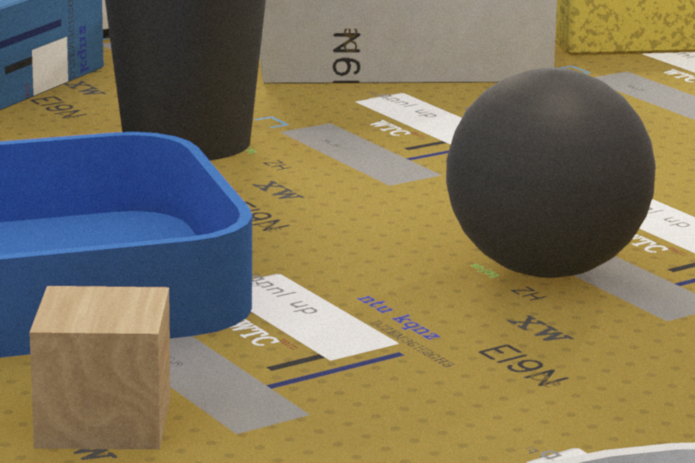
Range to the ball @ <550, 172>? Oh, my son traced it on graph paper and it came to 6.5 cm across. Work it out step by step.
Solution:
Physical size = 6.5 cm (from the question)
Edges: (446, 172), (655, 172)
Size in pixels = 655 - 446 = 209 px
Focal length: about 2170 px
Distance = focal length * physical size / size in pixels = 2170 * 6.5 / 209 = 67.5 cm
